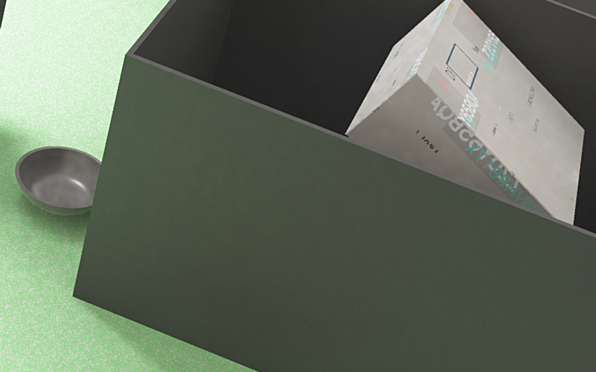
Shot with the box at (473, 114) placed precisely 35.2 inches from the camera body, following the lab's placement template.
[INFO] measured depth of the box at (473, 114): 35.2 inches
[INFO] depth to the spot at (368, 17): 42.7 inches
